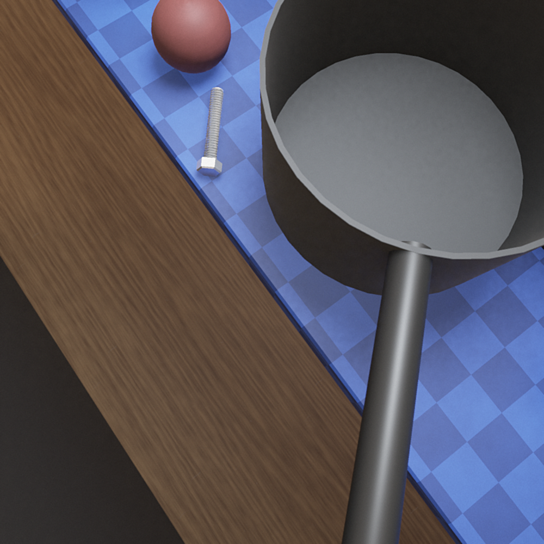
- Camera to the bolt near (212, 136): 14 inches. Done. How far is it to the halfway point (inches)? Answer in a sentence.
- That comes to 7 inches.
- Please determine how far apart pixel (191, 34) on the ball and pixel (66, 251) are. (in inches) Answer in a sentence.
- The Euclidean distance from pixel (191, 34) on the ball to pixel (66, 251) measures 33.9 inches.
